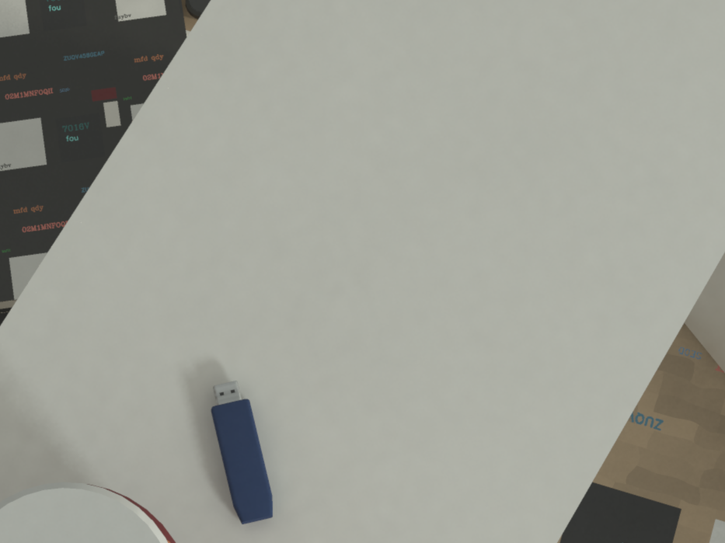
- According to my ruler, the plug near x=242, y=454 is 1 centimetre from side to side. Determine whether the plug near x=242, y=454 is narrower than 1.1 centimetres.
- yes
